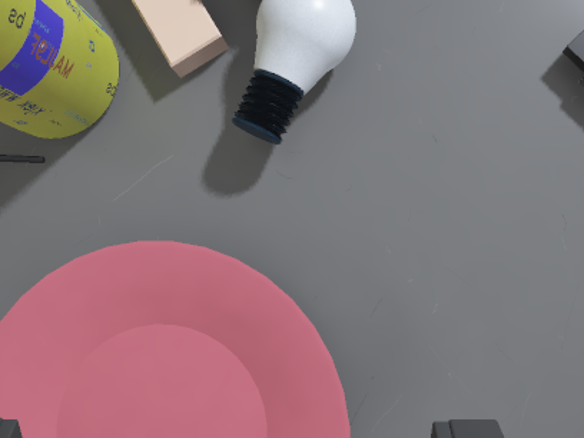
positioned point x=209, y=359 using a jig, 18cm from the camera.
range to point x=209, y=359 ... 18cm
